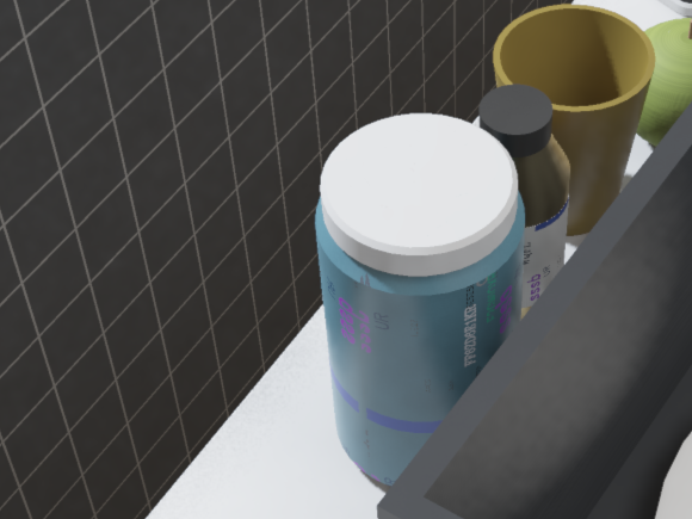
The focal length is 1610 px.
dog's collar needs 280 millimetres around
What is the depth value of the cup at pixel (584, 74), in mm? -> Somewhere near 756 millimetres.
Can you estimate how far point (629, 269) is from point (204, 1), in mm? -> Somewhere around 660 millimetres.
